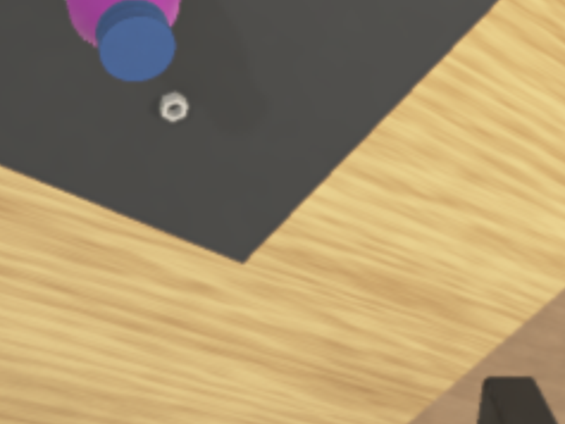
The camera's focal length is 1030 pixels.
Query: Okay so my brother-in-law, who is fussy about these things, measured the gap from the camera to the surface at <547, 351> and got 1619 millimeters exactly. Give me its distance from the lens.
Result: 1619 millimeters.
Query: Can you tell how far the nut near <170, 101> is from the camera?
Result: 430 millimeters.
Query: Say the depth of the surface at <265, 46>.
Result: 430 millimeters.
